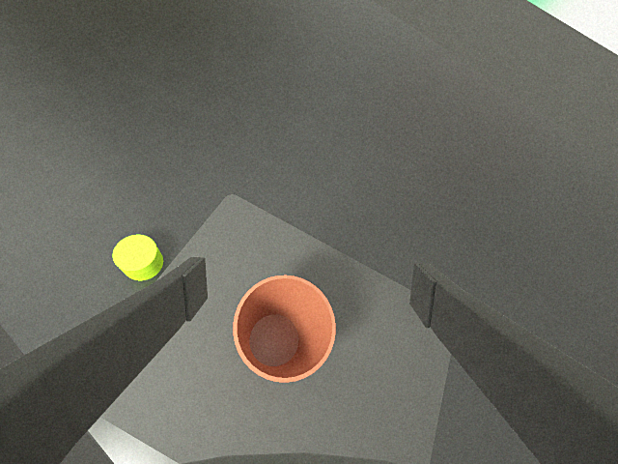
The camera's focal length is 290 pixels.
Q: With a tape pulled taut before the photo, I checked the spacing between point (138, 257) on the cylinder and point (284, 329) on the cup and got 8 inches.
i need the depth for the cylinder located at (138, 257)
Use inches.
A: 14.1 inches.
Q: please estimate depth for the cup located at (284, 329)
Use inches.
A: 15.2 inches.
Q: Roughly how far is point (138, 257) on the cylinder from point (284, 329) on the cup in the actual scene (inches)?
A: 8 inches.
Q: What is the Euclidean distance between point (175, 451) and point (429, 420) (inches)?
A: 12 inches.
